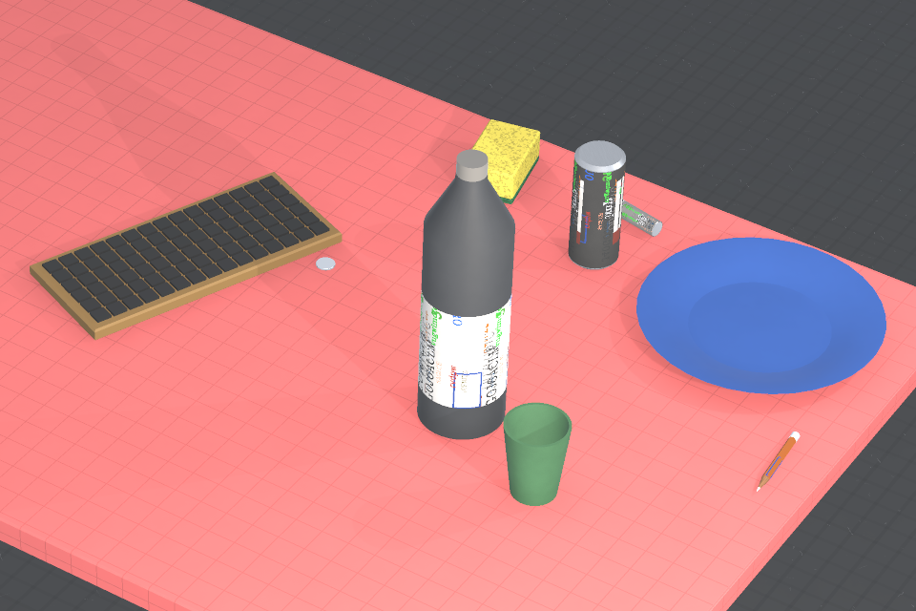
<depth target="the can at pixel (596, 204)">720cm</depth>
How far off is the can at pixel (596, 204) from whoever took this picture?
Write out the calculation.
Depth: about 720.0 cm (as stated)
No estimate is needed, so the answer is 720.0 cm.
